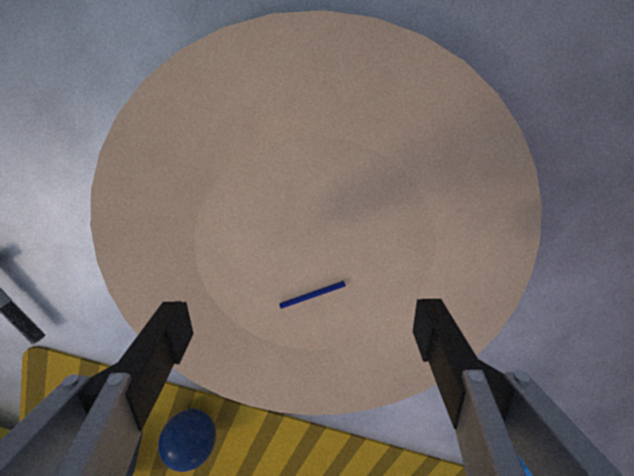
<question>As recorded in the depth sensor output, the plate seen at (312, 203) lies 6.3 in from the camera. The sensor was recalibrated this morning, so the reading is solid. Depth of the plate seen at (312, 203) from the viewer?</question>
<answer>6.3 in</answer>
